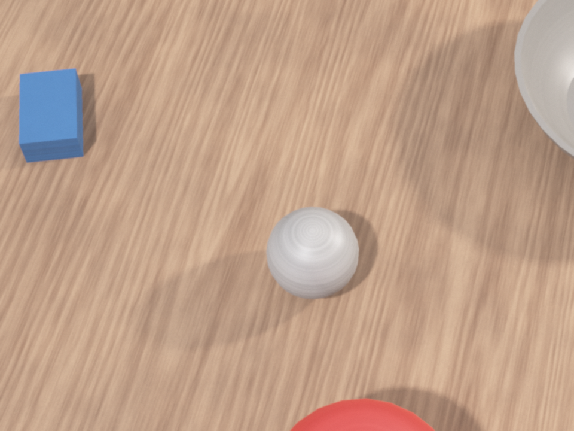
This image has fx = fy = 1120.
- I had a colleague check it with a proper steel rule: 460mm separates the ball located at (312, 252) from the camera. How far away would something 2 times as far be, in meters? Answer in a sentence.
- That comes to 0.92 metres.
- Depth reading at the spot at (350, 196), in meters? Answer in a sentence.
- The camera sees the spot at (350, 196) at a depth of 0.516 metres.
